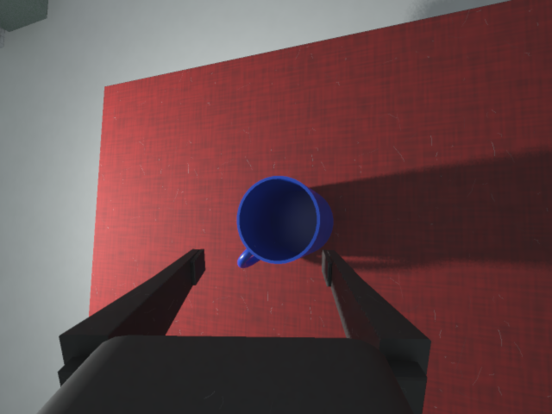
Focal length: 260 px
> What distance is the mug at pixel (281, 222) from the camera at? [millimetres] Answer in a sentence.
The mug at pixel (281, 222) has a depth from the camera of 370 millimetres.
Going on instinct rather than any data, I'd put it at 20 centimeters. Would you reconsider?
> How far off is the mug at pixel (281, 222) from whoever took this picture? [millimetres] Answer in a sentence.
The mug at pixel (281, 222) sits 370 millimetres from the camera.
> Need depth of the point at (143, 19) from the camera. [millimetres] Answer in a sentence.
The camera sees the point at (143, 19) at a depth of 1621 millimetres.
